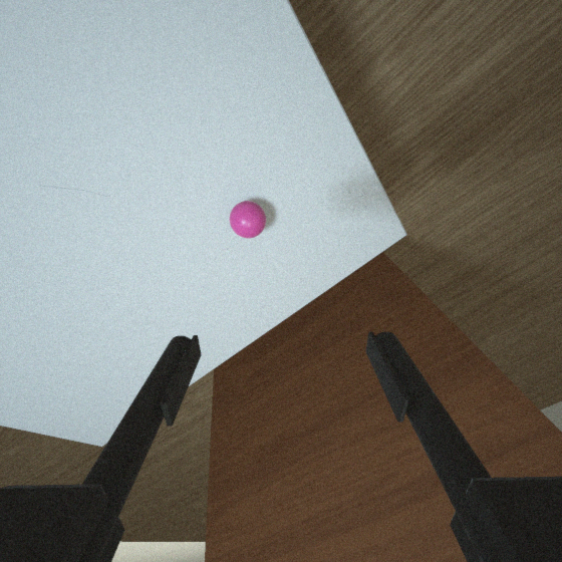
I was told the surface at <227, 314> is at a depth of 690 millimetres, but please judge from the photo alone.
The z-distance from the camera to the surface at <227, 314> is 406 millimetres.
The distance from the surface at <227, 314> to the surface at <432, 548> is 494 millimetres.
